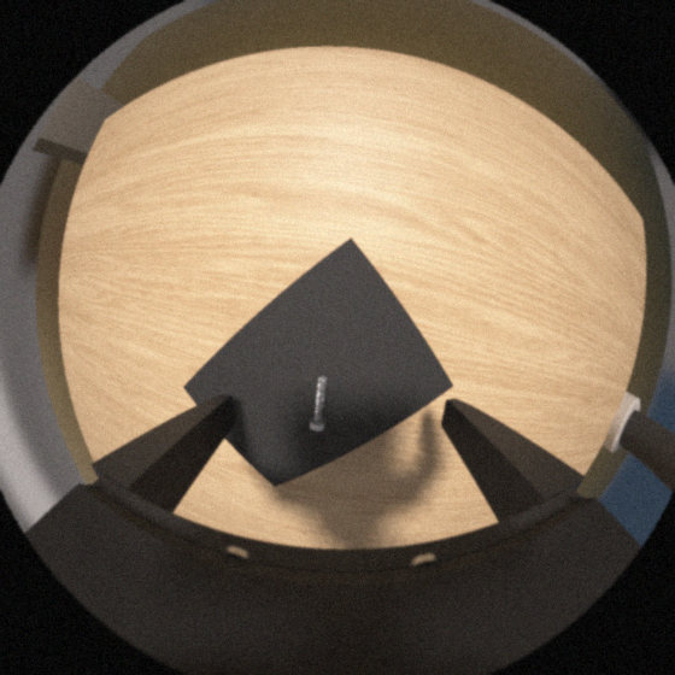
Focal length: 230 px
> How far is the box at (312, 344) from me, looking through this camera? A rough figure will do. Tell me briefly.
Maybe 4 inches.
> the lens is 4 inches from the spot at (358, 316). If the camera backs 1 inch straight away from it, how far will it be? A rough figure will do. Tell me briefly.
That comes to 5 inches.
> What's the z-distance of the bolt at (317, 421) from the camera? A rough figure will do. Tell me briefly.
It's 4 inches away.
